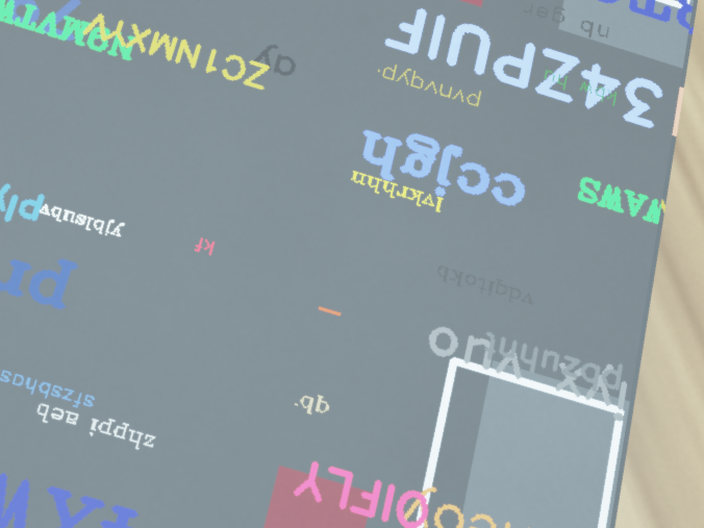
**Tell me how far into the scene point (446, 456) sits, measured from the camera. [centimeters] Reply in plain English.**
Point (446, 456) has a depth from the camera of 24.1 cm.

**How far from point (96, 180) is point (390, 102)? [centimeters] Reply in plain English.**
Taking depth into account, point (390, 102) and point (96, 180) are 4.5 cm apart.

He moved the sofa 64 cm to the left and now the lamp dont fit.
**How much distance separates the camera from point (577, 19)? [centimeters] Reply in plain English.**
Relative to the camera, point (577, 19) sits at a depth of 27.4 cm.

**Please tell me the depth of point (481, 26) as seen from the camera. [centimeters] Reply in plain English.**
The range from the camera to point (481, 26) is 26.9 cm.

